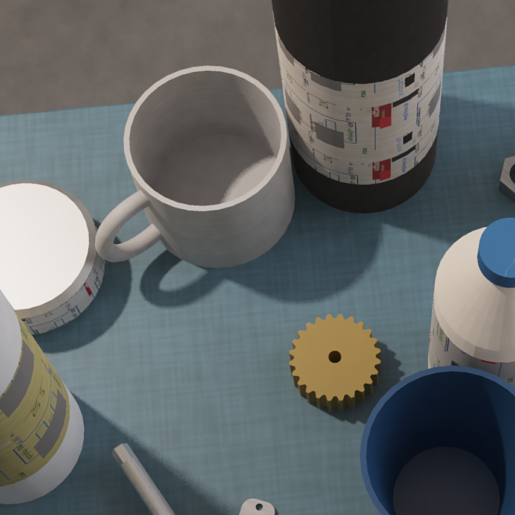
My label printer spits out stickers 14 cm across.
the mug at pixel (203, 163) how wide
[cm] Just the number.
9.1

